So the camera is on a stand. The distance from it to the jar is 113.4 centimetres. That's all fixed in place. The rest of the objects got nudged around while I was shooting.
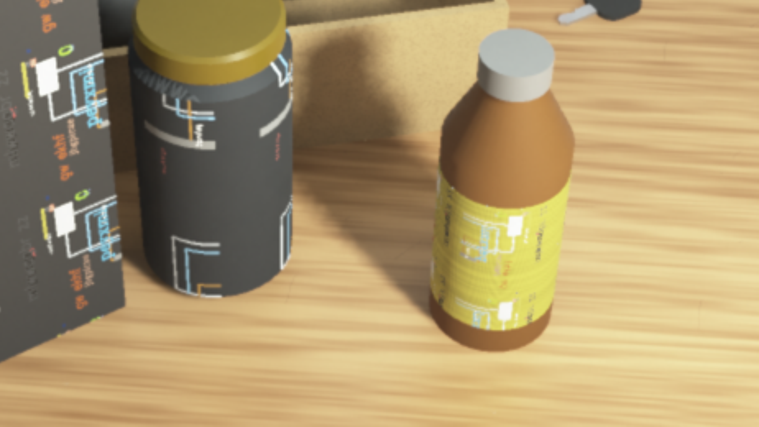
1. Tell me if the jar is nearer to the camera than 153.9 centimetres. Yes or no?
yes
